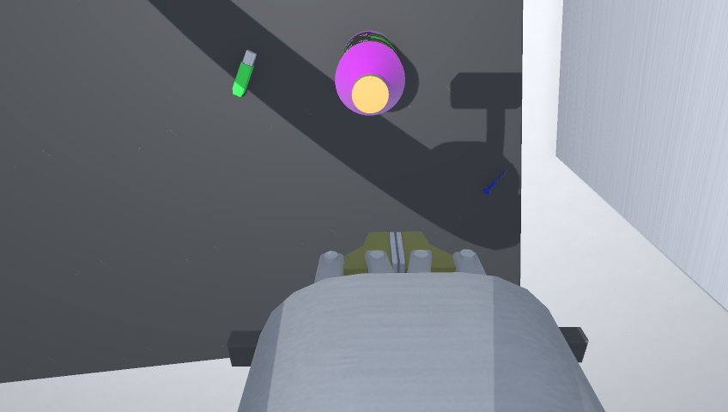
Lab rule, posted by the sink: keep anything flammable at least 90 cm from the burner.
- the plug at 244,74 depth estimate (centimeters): 51
